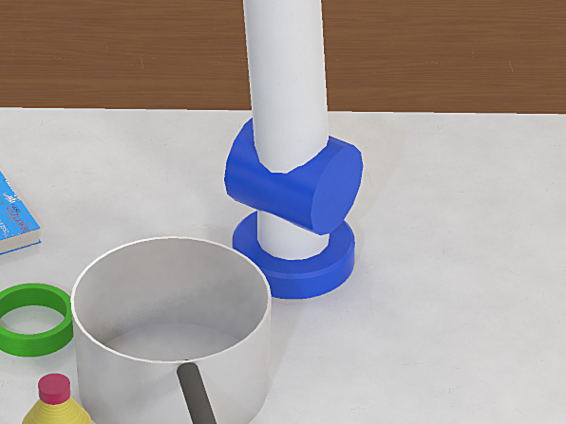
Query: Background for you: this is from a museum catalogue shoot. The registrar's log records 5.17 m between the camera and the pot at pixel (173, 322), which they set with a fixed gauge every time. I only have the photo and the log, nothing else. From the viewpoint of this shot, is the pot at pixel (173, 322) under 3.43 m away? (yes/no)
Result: no
